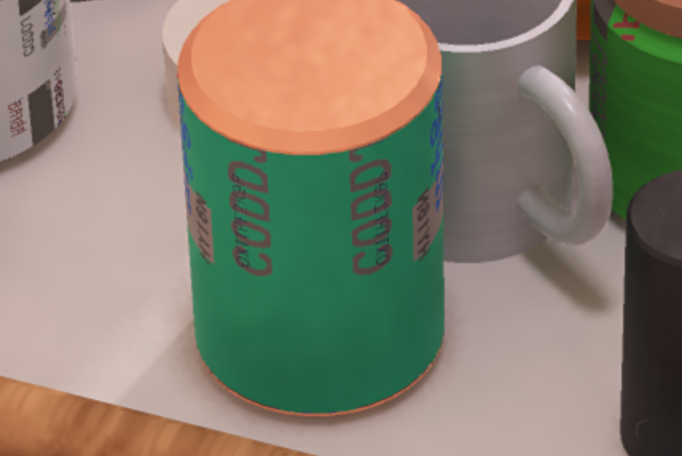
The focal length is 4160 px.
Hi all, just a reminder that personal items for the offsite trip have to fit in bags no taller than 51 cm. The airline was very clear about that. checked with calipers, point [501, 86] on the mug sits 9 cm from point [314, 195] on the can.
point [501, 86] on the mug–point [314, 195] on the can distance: 9 cm
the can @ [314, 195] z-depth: 114.6 cm
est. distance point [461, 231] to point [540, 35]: 7.4 cm
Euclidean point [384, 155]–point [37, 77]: 17.1 cm
